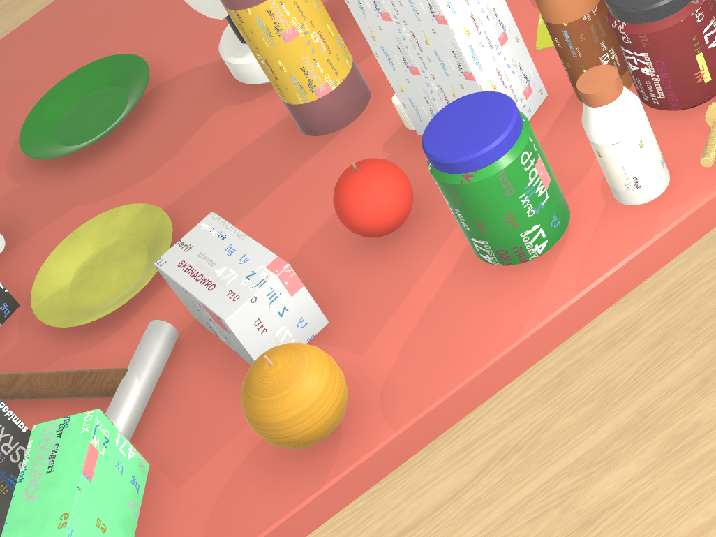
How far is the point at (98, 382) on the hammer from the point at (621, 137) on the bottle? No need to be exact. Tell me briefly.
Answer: Looks like 46 centimetres.
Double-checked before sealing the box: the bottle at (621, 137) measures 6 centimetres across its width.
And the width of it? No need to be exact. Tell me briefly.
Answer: According to the information above, 6 centimetres.
